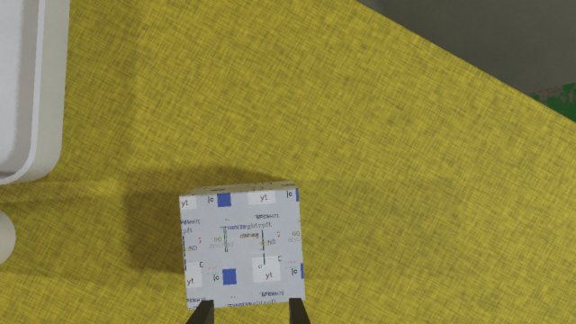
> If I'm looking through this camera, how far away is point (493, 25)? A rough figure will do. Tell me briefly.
The depth is 85 centimetres.
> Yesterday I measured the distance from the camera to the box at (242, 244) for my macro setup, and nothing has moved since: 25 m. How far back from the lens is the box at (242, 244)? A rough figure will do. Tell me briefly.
It looks closer to 25 centimetres, so I'd double-check that 25 m.
